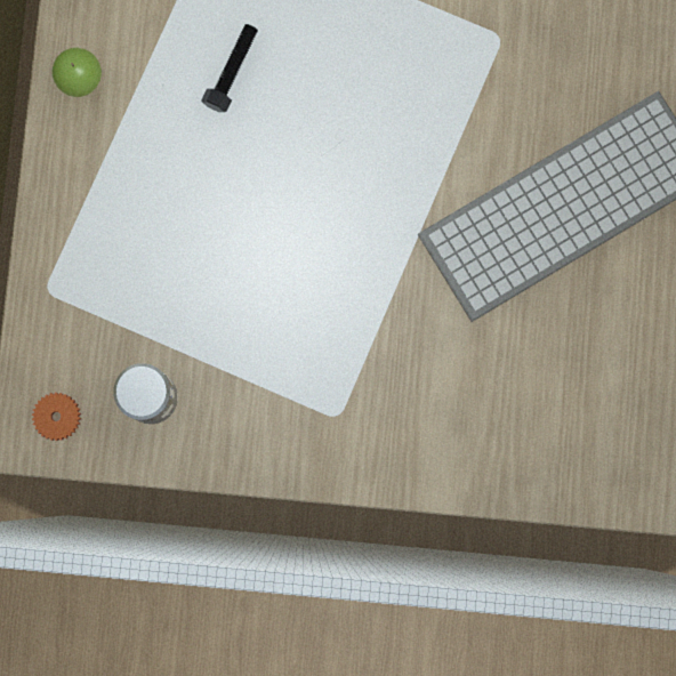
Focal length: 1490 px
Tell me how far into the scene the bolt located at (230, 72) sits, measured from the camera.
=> Roughly 1.87 meters from the viewpoint.
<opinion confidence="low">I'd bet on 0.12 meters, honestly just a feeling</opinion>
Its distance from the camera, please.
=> The bolt located at (230, 72) sits about 1.87 meters away.
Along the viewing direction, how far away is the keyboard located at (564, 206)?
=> 1.87 meters or so.
